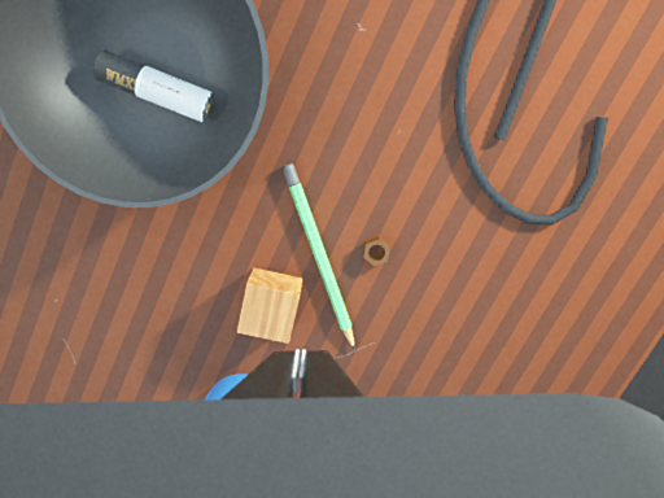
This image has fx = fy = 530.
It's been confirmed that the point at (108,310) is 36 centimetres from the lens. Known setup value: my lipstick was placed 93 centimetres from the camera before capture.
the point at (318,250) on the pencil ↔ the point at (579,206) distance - 17 centimetres
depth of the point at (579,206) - 34 centimetres
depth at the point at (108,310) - 36 centimetres
